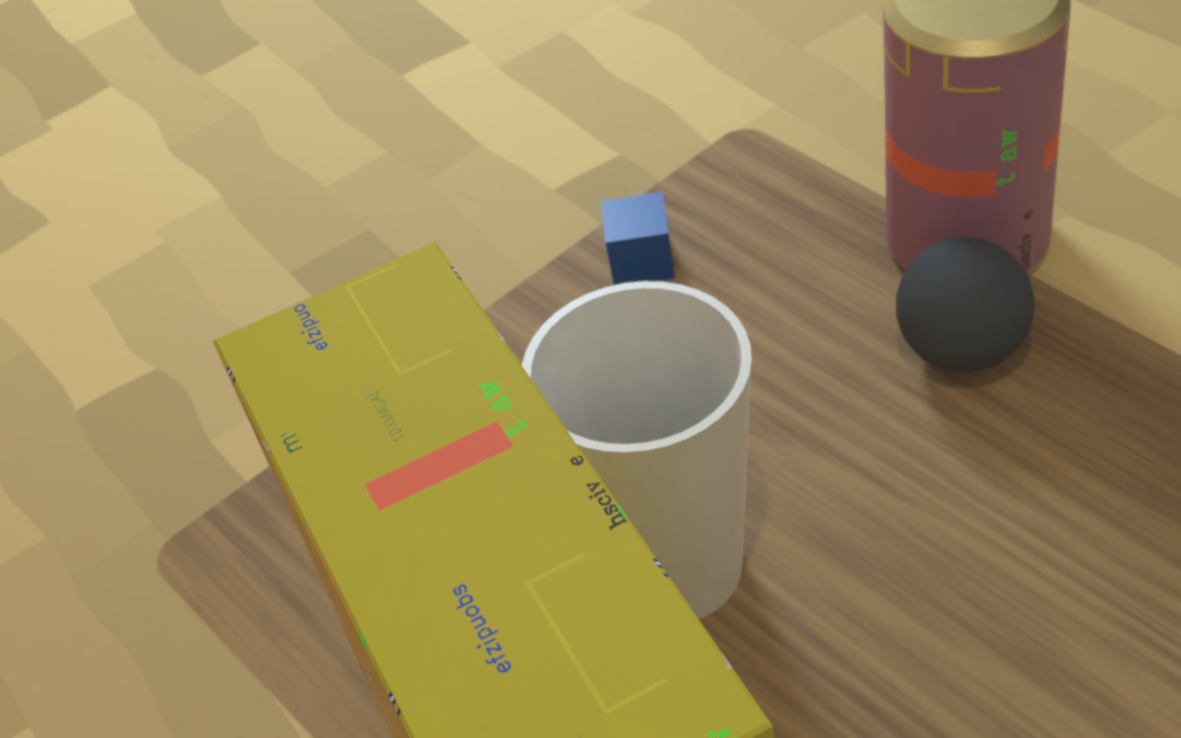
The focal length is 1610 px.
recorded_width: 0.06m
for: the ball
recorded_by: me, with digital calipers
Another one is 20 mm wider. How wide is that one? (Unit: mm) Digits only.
80
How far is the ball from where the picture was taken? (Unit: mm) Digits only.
707
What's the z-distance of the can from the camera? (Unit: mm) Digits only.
705
